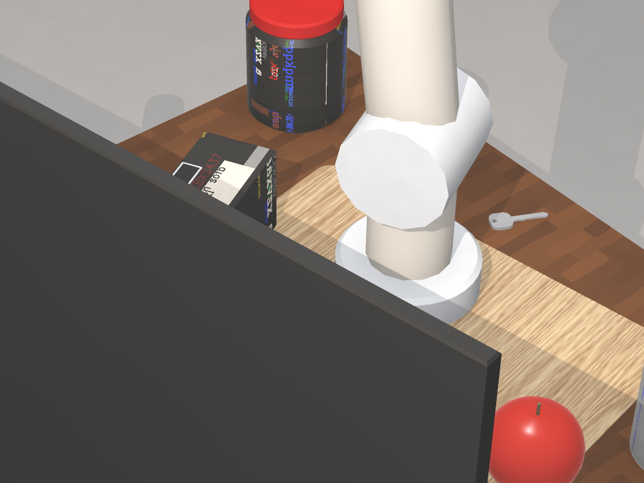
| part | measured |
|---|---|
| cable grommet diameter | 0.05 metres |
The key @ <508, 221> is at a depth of 1.42 metres.
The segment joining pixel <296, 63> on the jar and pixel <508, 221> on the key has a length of 0.22 metres.
